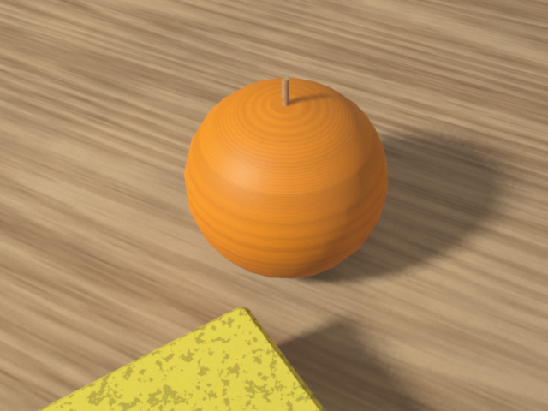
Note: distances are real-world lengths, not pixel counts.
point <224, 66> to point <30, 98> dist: 9.7 cm.
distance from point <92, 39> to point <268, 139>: 19.7 cm.
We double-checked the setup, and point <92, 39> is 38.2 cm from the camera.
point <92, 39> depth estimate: 38.2 cm.
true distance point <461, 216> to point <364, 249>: 4.4 cm.
